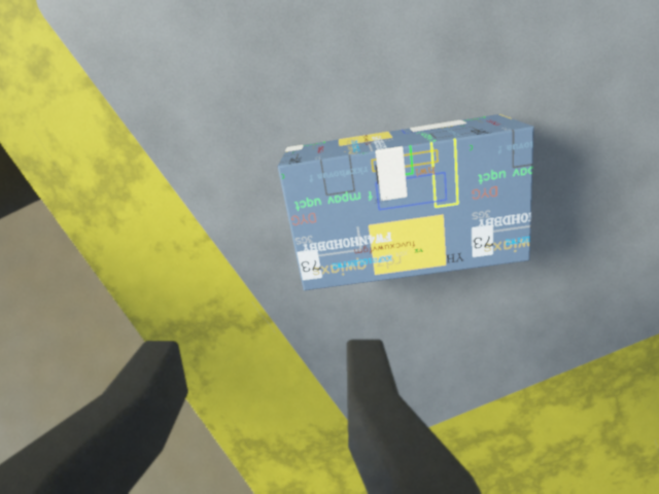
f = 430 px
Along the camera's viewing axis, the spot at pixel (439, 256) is 19.7 cm out.
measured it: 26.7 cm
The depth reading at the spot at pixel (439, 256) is 26.7 cm.
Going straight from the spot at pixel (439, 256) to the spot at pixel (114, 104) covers 23.4 cm.
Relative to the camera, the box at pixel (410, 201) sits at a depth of 25.3 cm.
